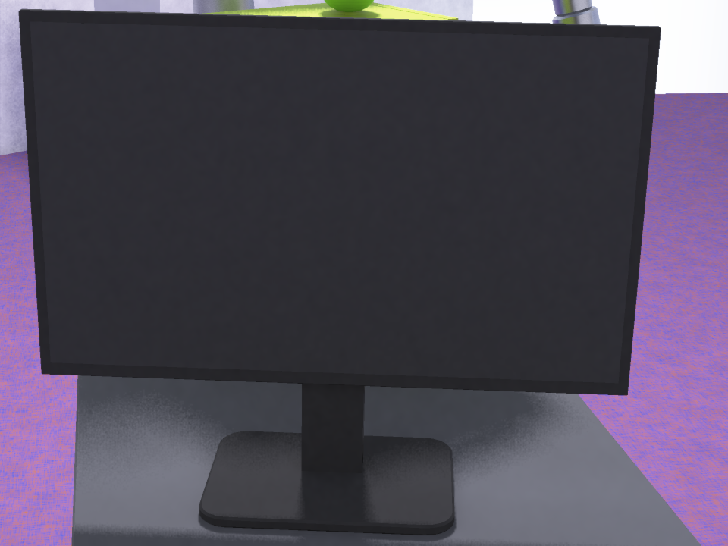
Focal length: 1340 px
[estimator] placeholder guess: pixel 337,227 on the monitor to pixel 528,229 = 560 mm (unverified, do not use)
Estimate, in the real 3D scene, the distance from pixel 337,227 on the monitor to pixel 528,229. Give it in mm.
161

